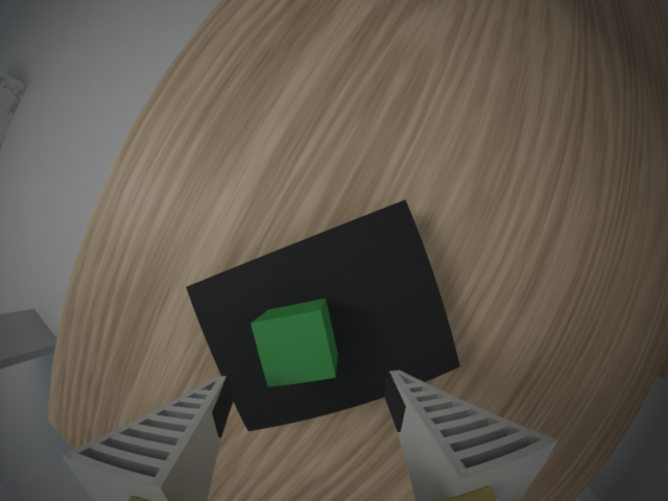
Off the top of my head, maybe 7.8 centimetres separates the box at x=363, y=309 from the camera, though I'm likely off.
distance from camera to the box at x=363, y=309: 15.3 centimetres
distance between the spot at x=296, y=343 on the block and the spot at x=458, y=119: 17.8 centimetres
